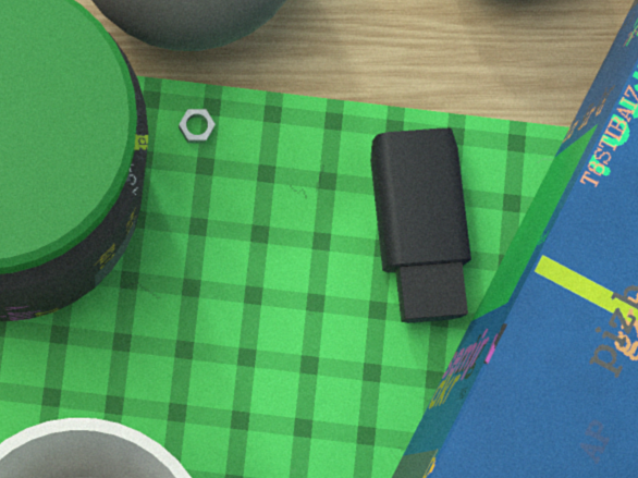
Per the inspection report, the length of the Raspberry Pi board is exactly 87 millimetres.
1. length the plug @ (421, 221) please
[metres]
Roughly 0.058 metres
